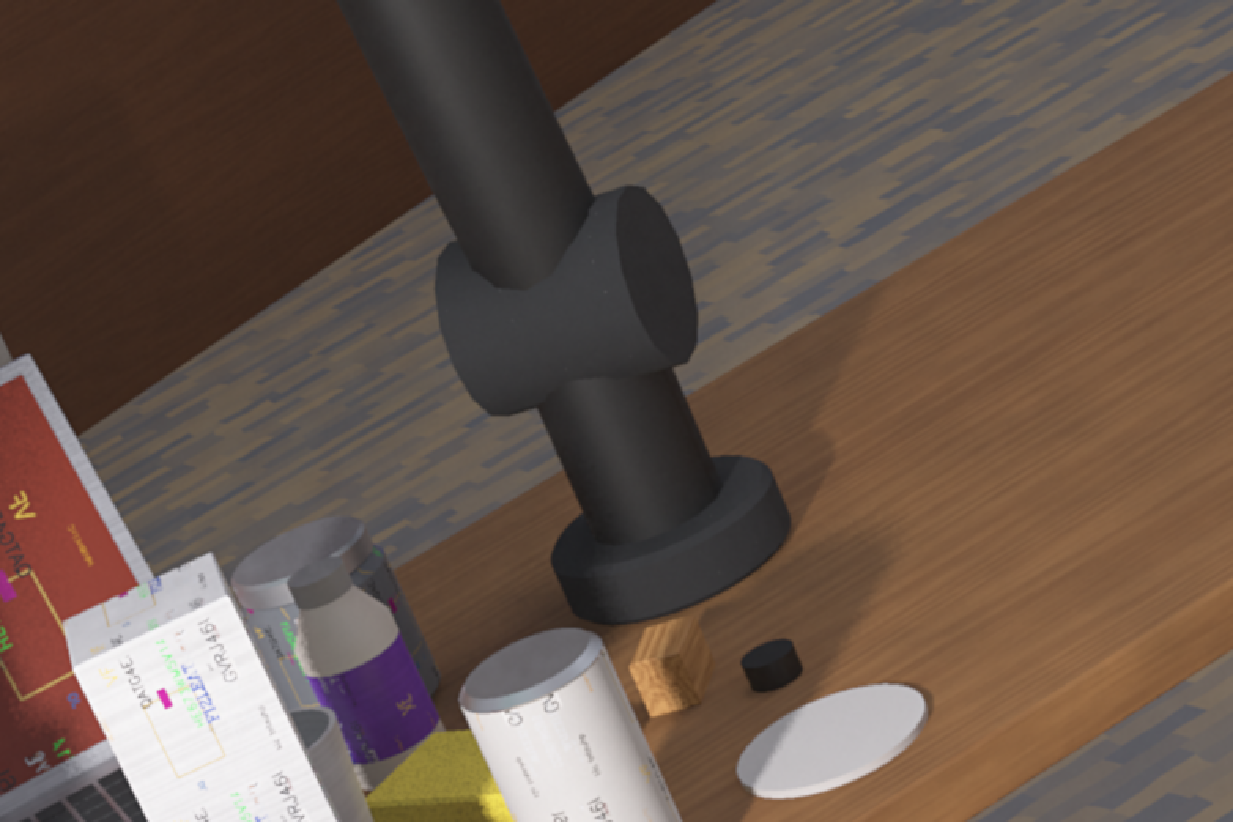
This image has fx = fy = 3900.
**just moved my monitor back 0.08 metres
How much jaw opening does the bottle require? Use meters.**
0.05 metres

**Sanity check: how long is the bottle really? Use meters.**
0.11 metres

